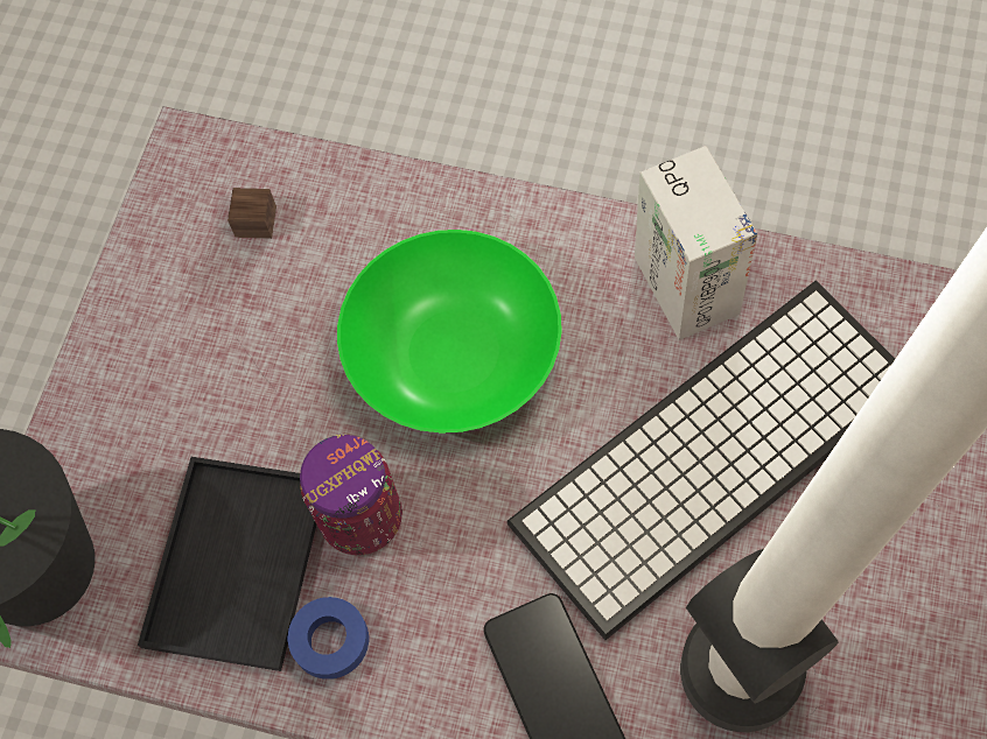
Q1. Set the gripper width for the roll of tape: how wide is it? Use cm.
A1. About 6.2 cm.

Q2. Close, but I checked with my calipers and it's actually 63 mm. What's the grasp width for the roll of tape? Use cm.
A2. 6.3 cm.

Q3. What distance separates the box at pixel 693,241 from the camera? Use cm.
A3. About 120.5 cm.

